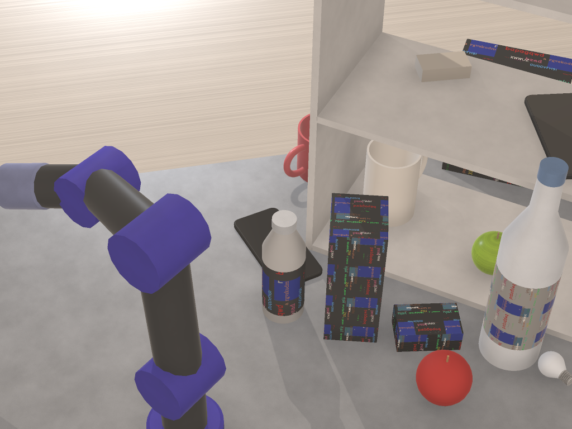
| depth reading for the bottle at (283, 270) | 1.253 m |
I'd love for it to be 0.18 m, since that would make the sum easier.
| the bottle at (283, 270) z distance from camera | 1.253 m |
